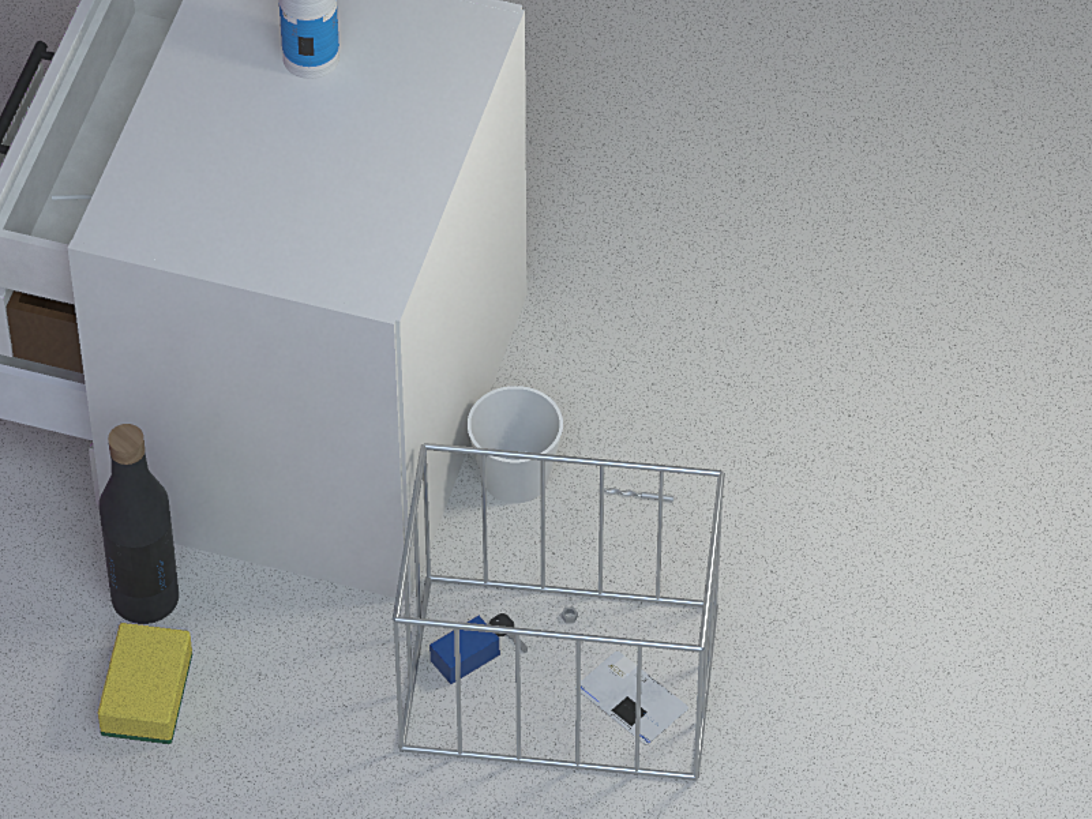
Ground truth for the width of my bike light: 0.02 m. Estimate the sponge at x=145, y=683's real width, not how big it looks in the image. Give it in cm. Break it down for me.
Depth ≈ 396.3 cm
Endpoints: (106, 674), (183, 692)
Size in pixels = √((183 - 106)² + (692 - 674)²) = 79 px
Focal length ≈ 4640 px
Real size = depth × size in pixels / focal length = 396.3 × 79 / 4640 = 6.7 cm
